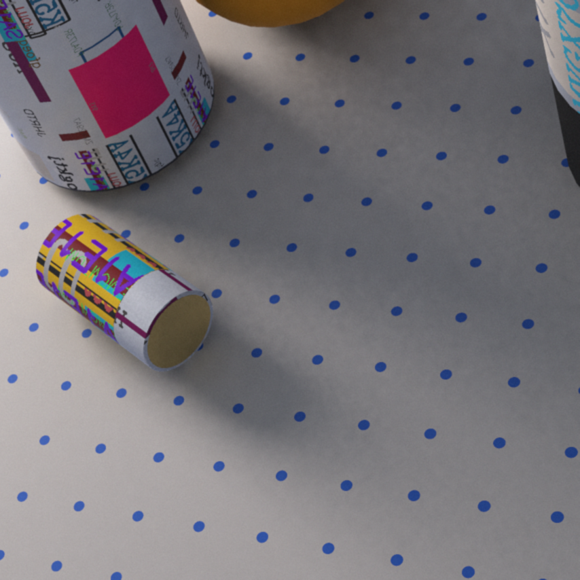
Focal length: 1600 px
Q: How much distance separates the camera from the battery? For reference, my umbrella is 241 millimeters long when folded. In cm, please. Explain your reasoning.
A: Real size ≈ 2.5 cm
Edges: (96, 326), (150, 255)
Size in pixels = sqrt((150 - 96)^2 + (326 - 255)^2) = 89 px
Distance = focal length * real size / size in pixels = 1600 * 2.5 / 89 = 44.9 cm
